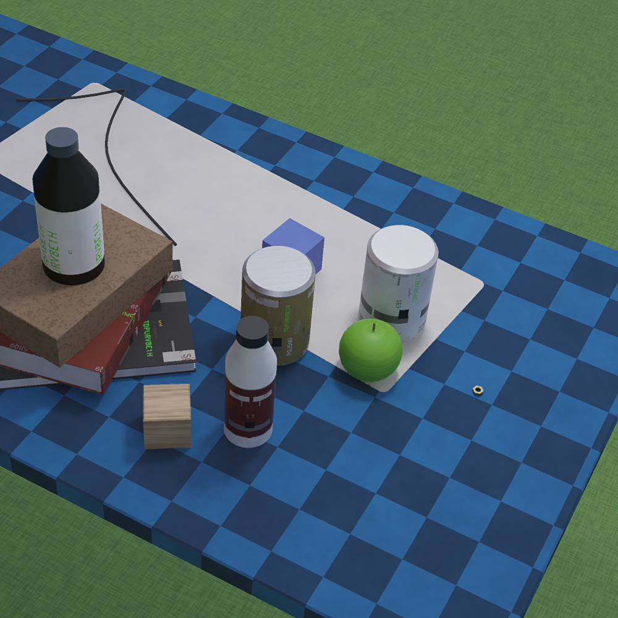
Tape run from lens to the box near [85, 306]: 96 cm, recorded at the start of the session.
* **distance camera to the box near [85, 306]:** 96 cm.
